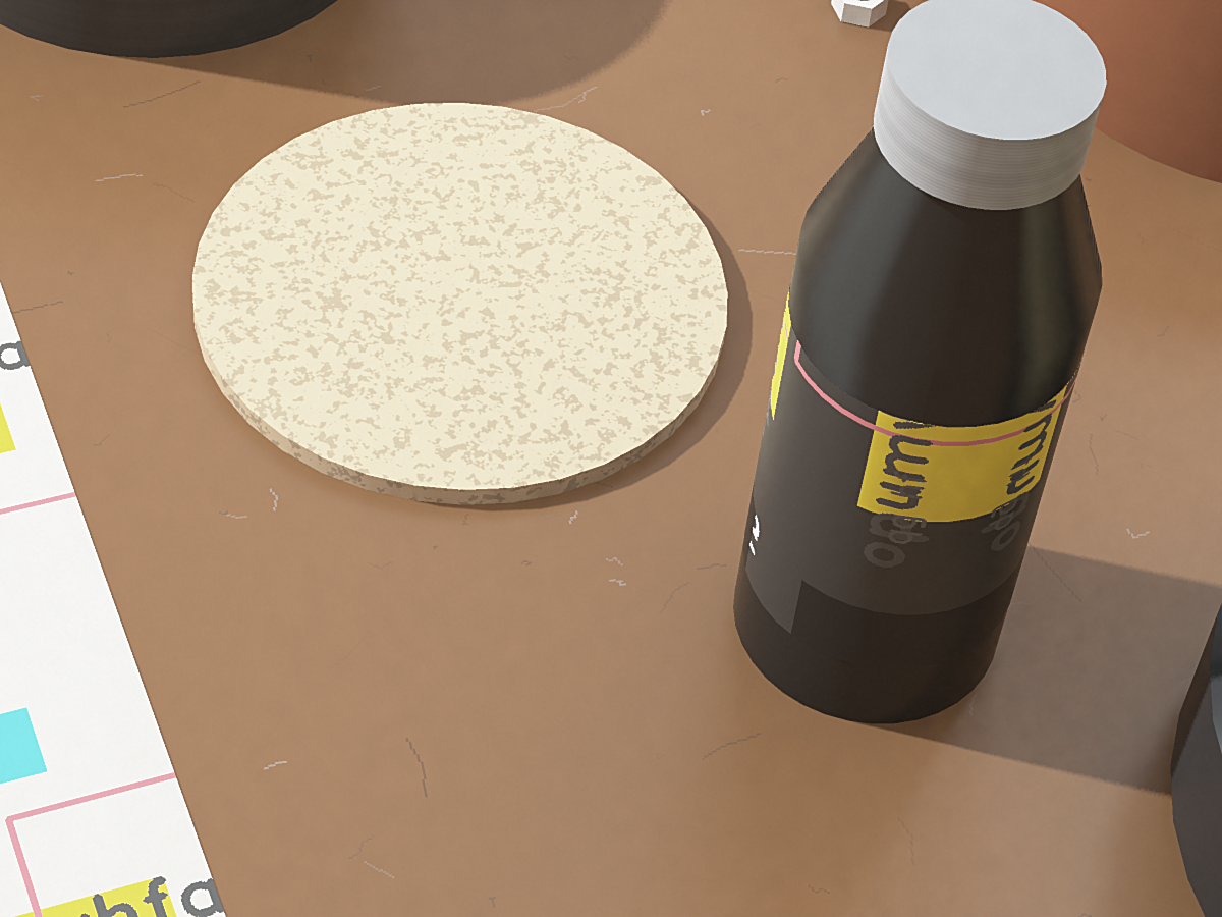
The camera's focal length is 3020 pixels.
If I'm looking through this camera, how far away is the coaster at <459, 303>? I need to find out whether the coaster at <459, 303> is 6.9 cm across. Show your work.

True span ≈ 9.5 cm
Endpoints: (193, 304), (726, 304)
Span in the image = 726 - 193 = 533 px
Distance from the camera = focal length · true span / span in the image = 3020 · 9.5 / 533 = 53.8 cm
